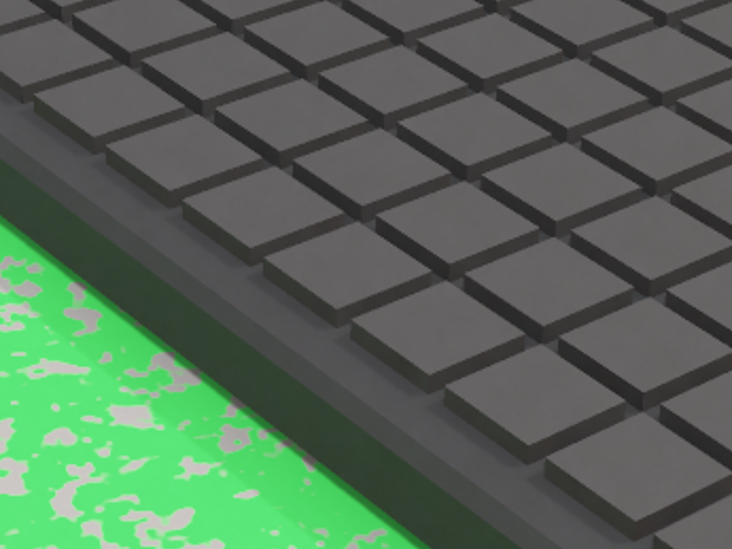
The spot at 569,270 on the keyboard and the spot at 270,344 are 4.2 cm apart.
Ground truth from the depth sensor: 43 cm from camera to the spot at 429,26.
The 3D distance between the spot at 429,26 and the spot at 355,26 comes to 1.2 cm.
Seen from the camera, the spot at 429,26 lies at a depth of 43 cm.
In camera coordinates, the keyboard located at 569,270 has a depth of 36.8 cm.
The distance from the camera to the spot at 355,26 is 42.9 cm.
